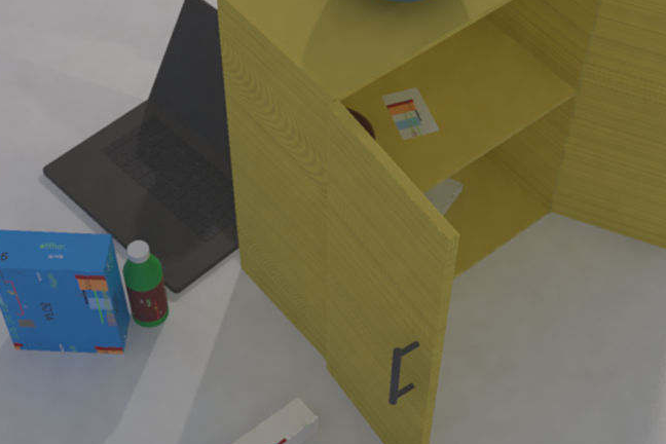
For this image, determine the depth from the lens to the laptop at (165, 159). about 204 cm
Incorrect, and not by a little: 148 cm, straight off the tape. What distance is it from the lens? 148 cm
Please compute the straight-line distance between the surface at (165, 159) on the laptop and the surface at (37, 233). about 28 cm
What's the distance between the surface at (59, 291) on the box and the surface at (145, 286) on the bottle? about 9 cm
